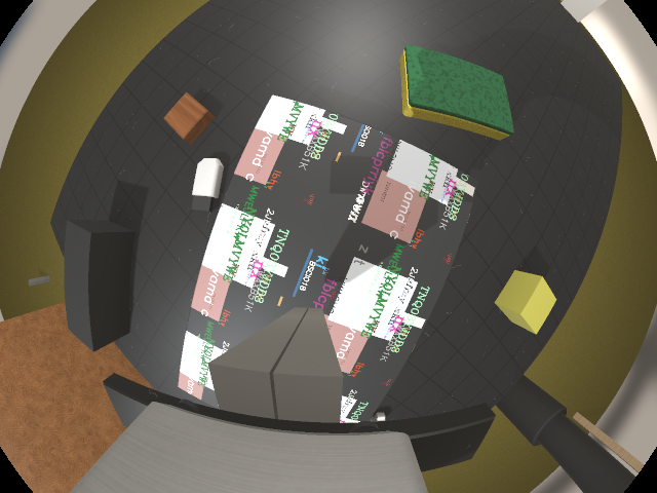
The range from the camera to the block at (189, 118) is 172 mm.
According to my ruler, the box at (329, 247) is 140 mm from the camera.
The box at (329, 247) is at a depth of 140 mm.
